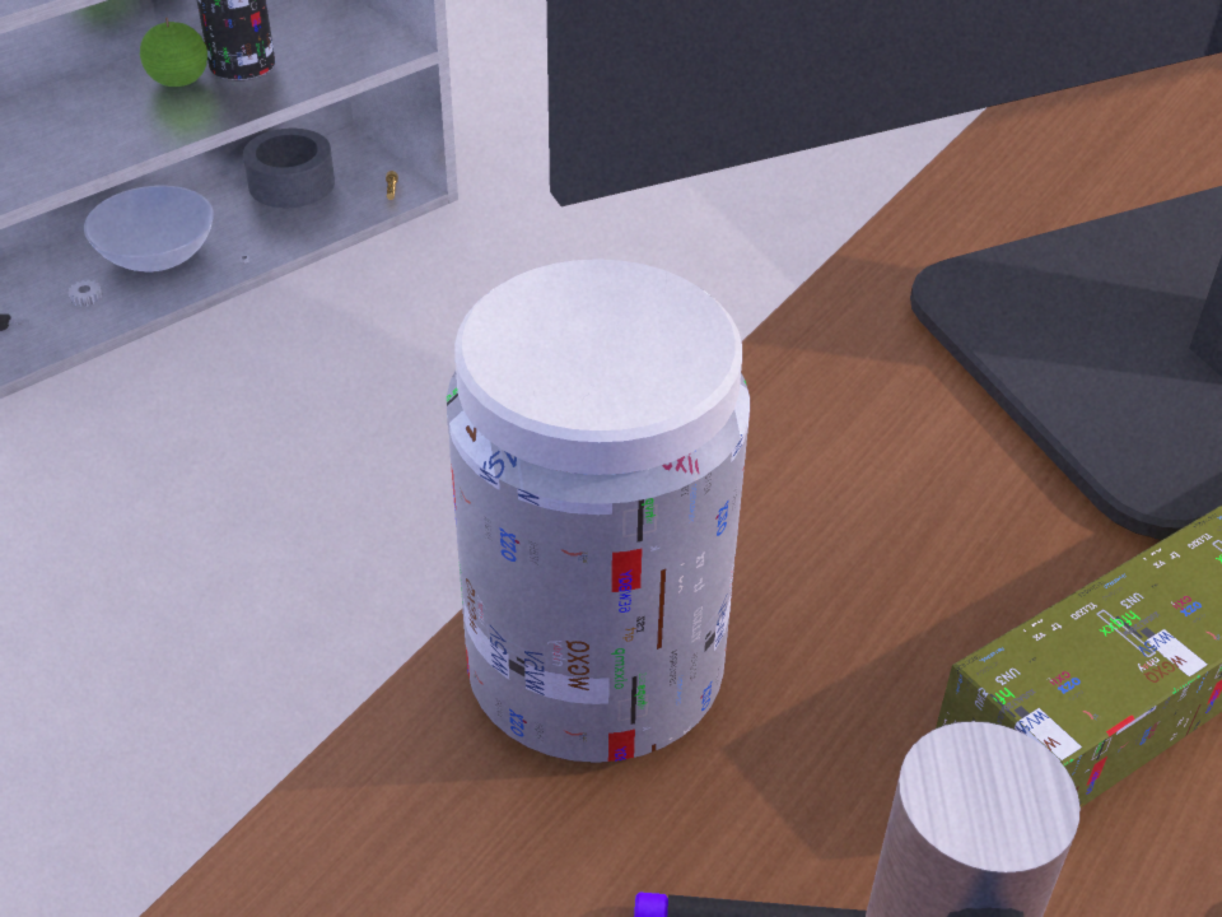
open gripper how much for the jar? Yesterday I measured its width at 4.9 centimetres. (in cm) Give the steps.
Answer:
Physical size = 4.9 cm (as stated)
Answer: 4.9 cm
